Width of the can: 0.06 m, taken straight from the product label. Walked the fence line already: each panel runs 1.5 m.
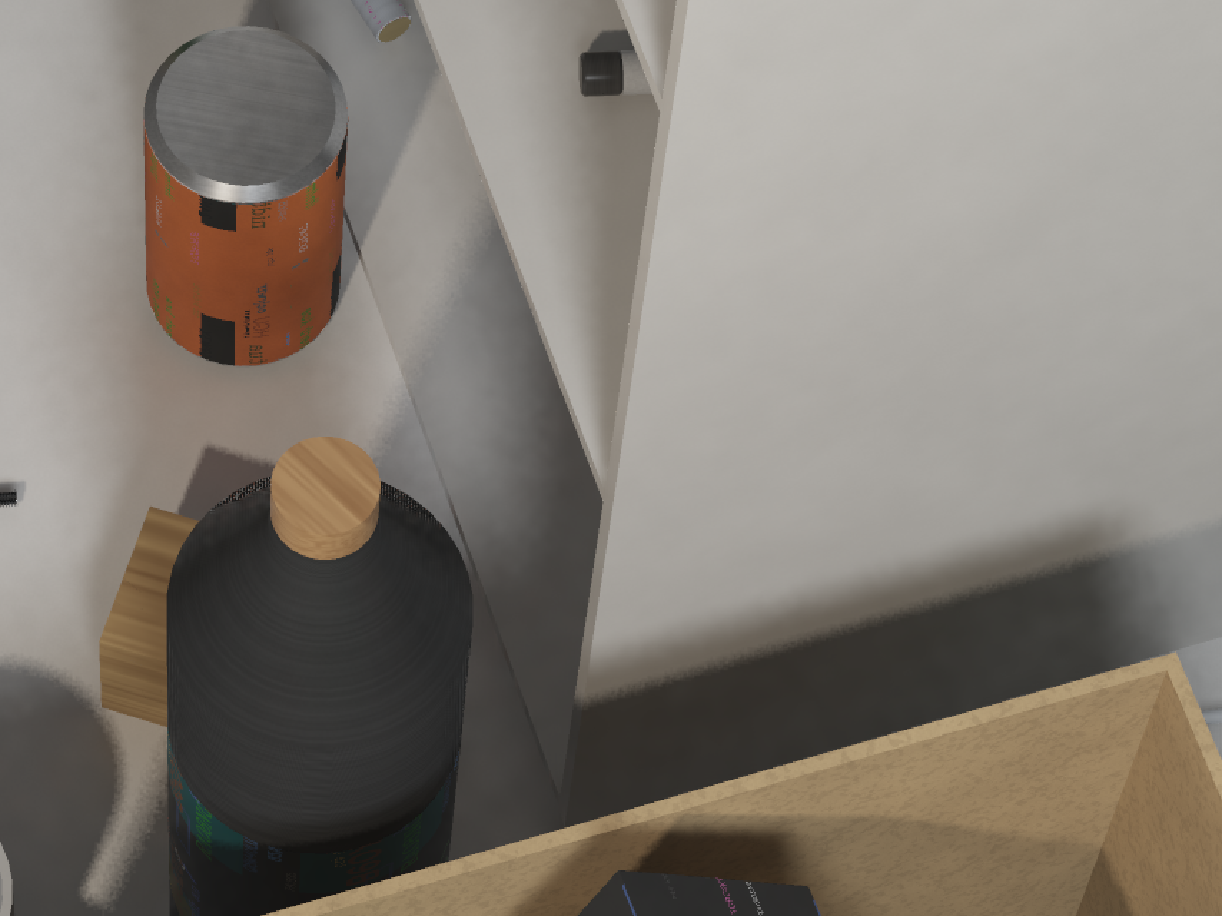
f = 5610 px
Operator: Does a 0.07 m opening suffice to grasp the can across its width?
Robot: yes
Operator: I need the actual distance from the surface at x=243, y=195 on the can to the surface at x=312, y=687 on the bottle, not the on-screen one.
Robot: Straight line: 0.25 m.
